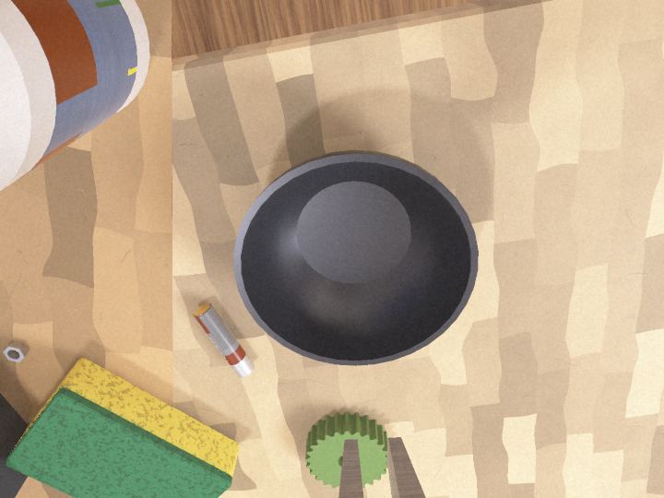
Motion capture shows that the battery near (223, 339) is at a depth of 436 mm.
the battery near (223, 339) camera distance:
436 mm.
